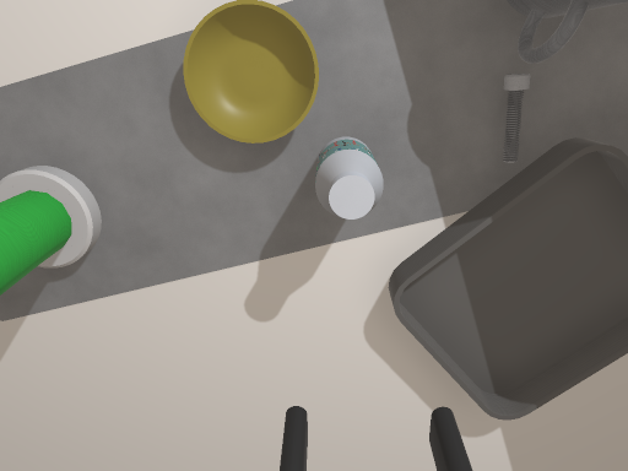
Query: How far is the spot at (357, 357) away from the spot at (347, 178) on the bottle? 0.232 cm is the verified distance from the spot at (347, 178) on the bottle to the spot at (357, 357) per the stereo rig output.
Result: I think there's been a mix-up: it looks like 0.232 m, not 0.232 cm.
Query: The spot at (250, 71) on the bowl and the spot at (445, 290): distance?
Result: About 0.259 m apart.
